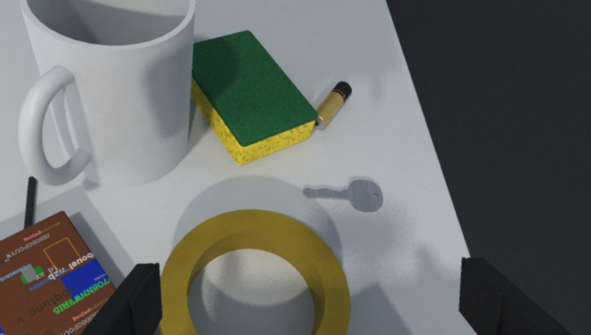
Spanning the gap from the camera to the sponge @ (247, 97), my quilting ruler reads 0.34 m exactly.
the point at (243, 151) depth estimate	0.323 m.
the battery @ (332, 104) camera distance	0.376 m.
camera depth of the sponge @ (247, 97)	0.34 m.
